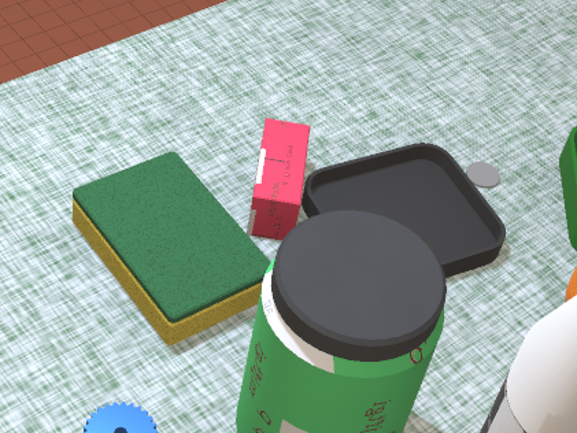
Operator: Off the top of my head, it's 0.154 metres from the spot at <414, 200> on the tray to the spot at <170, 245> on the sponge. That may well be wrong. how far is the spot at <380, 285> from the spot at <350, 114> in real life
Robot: roughly 0.278 metres
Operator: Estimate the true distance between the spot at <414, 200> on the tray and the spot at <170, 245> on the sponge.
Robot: Around 0.164 metres, point to point.
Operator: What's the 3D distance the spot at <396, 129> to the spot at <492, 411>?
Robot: Close to 0.29 metres.
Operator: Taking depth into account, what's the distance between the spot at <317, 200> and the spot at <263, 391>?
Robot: Roughly 0.194 metres.
